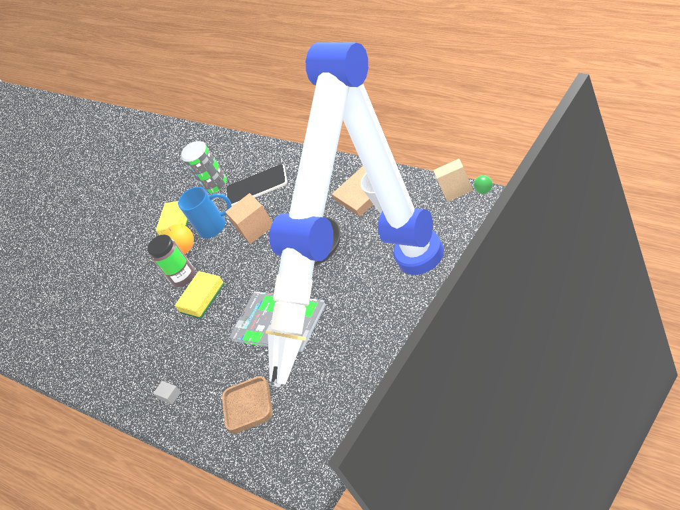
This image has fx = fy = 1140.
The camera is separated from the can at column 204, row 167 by 2.68 m.
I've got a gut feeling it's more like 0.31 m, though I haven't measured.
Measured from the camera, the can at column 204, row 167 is 2.68 m away.
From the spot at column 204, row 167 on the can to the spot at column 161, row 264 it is 0.3 m.
